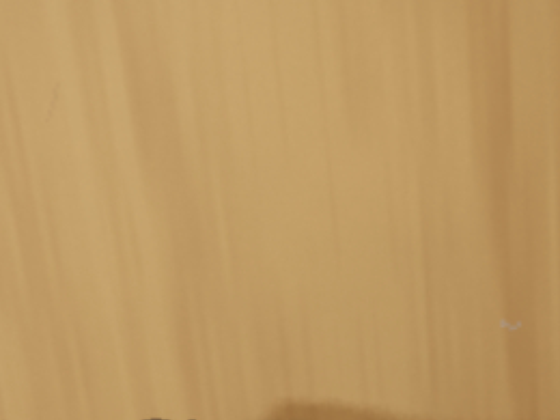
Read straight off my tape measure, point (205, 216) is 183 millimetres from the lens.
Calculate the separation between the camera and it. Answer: 183 millimetres
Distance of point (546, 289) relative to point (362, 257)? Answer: 41 millimetres
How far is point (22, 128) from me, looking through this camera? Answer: 184 millimetres
